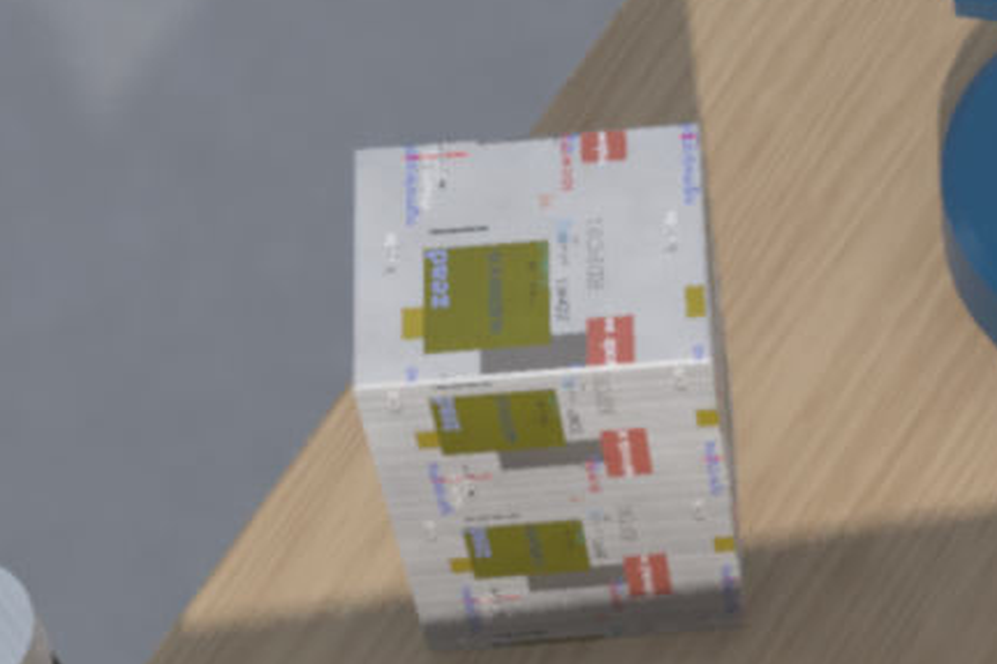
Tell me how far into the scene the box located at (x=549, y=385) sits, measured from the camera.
about 824 mm

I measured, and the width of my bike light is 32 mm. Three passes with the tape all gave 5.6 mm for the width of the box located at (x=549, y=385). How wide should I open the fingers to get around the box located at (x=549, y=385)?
About 82 mm, going by the photo. Is 5.6 mm a typo?

